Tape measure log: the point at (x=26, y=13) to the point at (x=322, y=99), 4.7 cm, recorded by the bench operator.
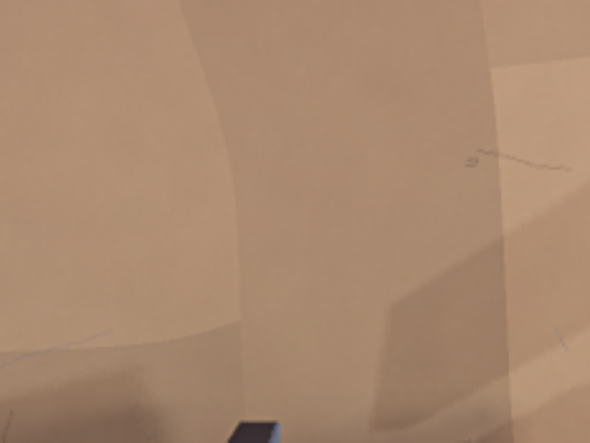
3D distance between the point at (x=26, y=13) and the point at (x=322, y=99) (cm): 4.7
